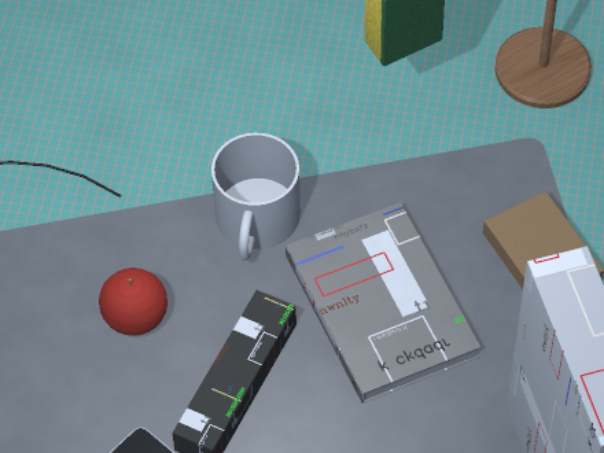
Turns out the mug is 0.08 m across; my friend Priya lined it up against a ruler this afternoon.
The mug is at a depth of 2.18 m.
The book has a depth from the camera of 2.1 m.
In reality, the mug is 0.08 m wide.
